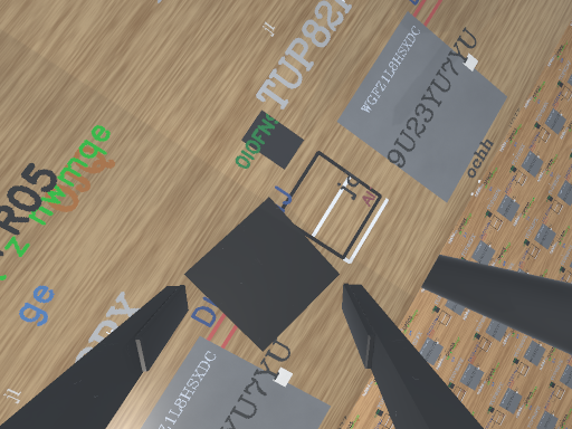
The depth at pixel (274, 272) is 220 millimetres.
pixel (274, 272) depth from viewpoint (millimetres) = 220
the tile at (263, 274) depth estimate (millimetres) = 218
